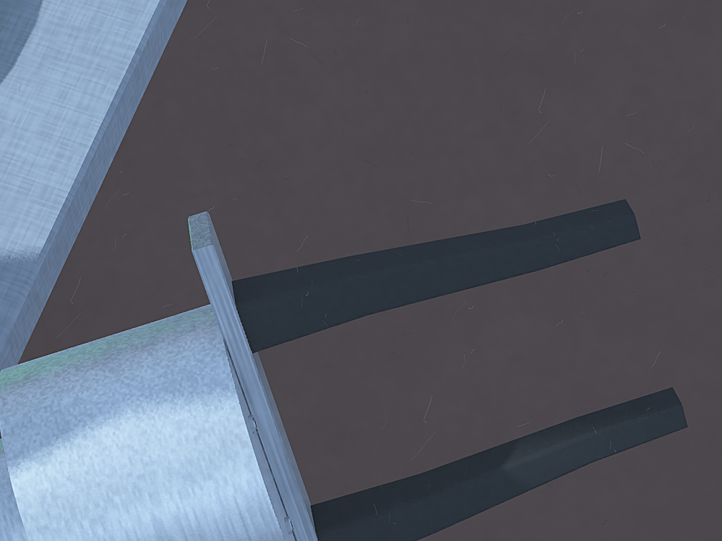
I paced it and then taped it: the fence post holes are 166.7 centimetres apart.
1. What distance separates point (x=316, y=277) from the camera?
Roughly 57.7 centimetres.
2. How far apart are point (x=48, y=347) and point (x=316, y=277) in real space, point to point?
Roughly 122.2 centimetres.
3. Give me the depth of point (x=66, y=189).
Roughly 79.2 centimetres.
